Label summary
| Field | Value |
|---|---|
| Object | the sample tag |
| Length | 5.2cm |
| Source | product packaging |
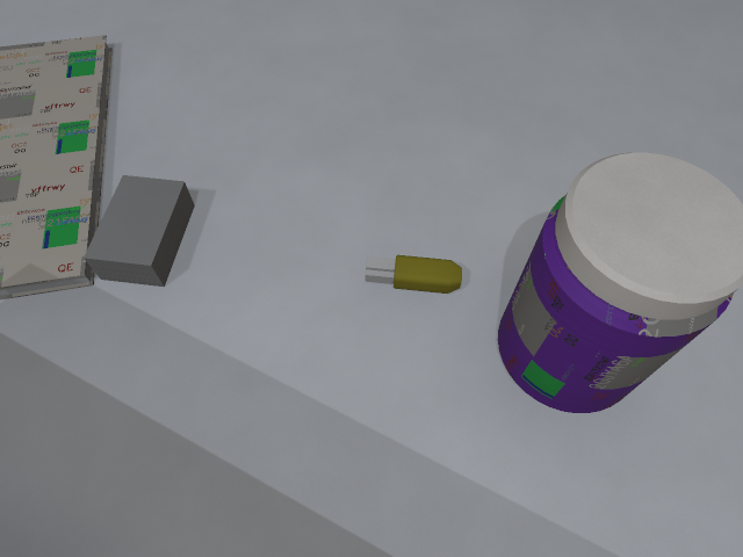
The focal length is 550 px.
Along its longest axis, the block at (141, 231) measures 5.9cm.
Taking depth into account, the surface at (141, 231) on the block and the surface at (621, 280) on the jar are 22.7cm apart.
